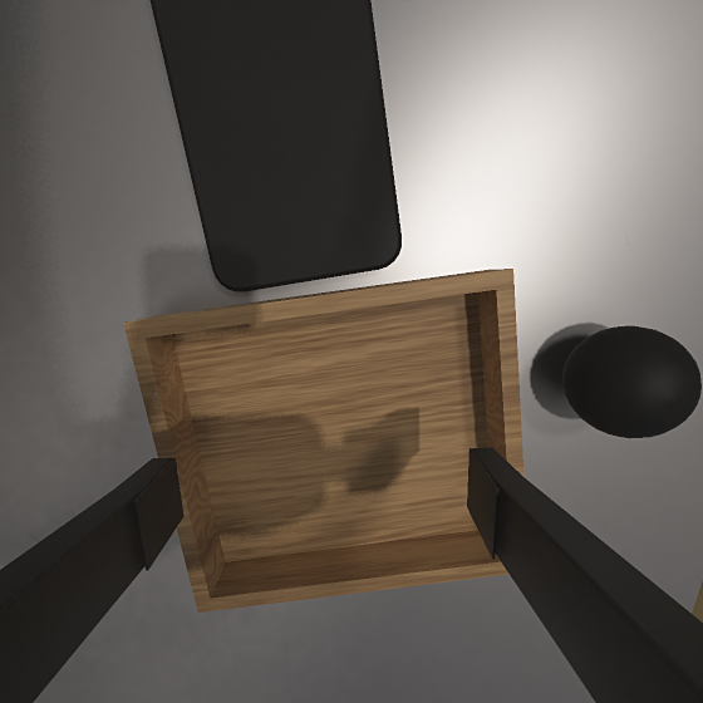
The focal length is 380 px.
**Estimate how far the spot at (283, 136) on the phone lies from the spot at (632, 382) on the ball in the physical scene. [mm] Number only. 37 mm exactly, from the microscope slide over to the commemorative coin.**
150

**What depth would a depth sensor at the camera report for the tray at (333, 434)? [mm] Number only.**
169

